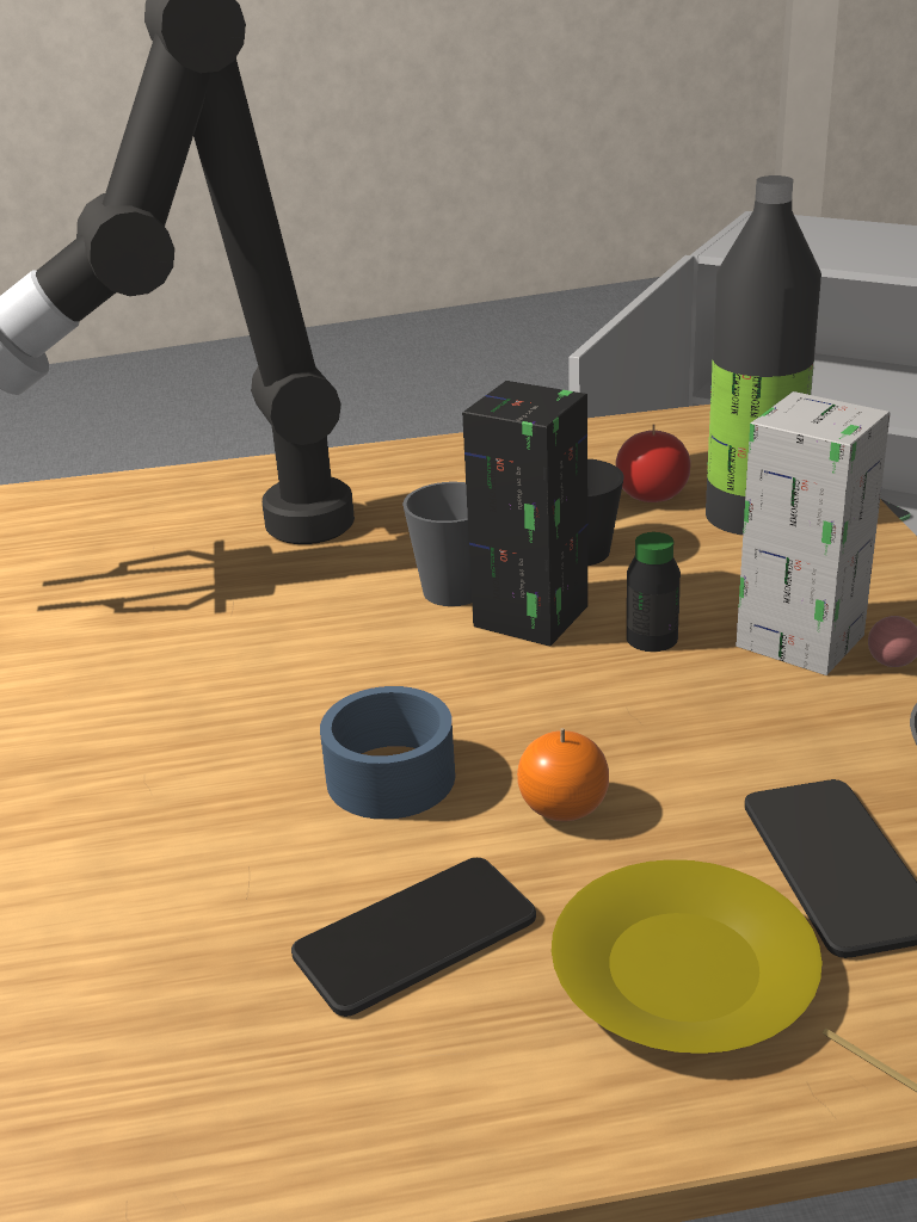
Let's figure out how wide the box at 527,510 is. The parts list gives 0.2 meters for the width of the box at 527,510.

0.2 meters

